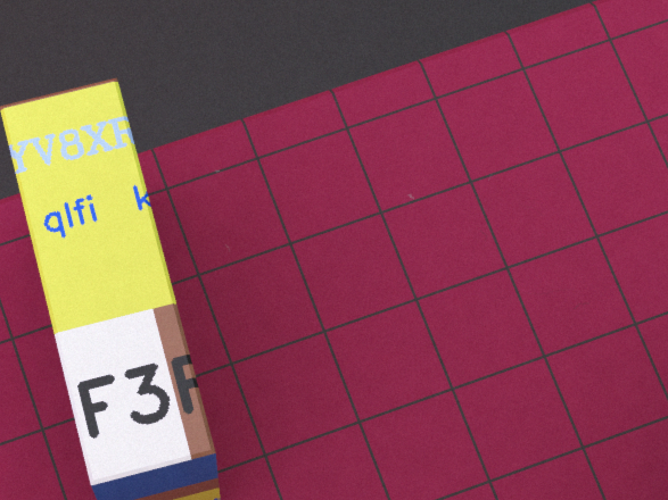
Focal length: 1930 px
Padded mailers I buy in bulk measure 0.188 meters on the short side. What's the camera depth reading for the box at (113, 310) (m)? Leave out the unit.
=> 0.407
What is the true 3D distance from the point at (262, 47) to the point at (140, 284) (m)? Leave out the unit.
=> 1.129
